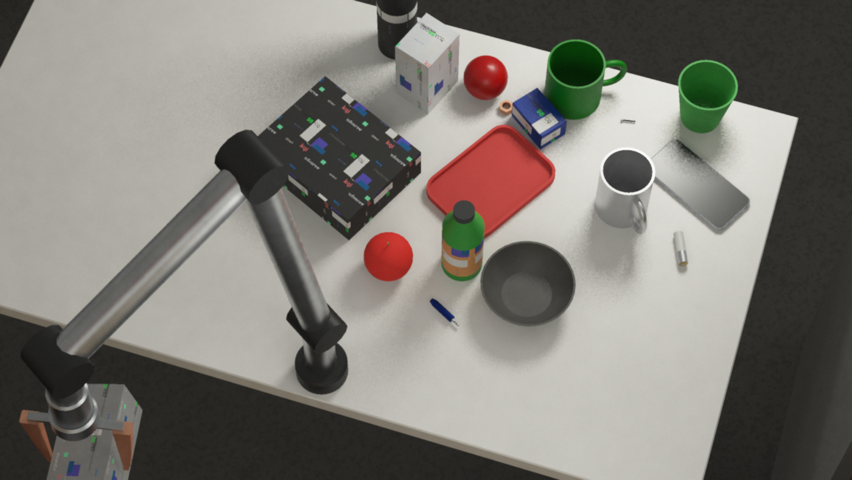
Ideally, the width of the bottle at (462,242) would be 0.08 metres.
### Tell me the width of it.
0.06 metres

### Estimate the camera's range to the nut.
2.82 metres

